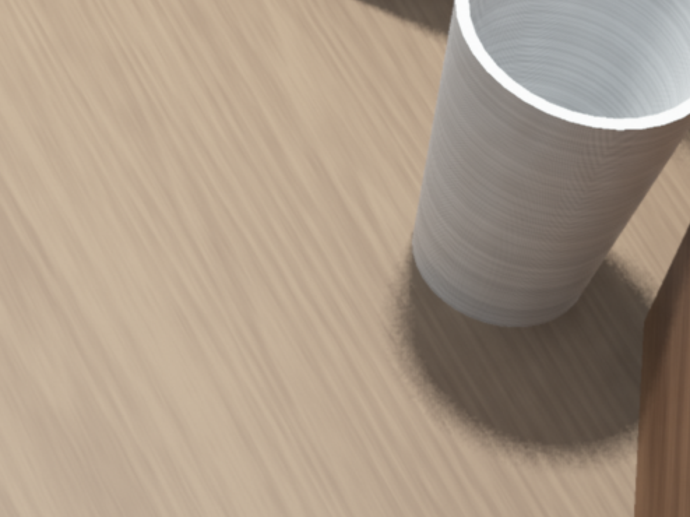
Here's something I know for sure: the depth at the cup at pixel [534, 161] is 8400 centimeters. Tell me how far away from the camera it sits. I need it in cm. About 75.6 centimeters, going by the photo. Is 8400 centimeters a typo?
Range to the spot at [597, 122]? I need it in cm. 74.1 centimeters.
